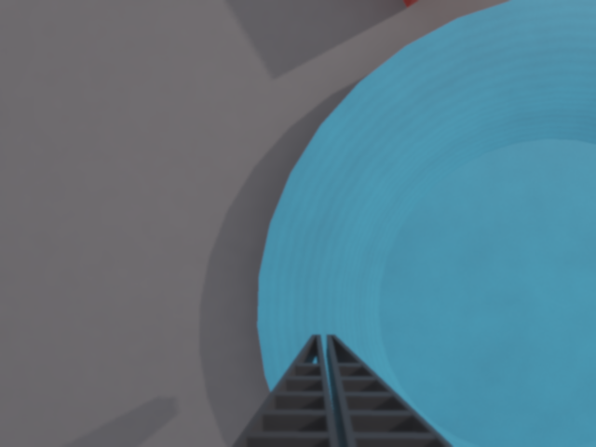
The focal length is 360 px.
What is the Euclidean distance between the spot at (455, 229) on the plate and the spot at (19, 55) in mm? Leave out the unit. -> 213
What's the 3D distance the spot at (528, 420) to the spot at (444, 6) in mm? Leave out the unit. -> 200
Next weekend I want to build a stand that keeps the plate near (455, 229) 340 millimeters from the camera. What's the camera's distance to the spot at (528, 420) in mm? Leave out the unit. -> 177
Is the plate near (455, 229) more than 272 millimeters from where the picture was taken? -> No.
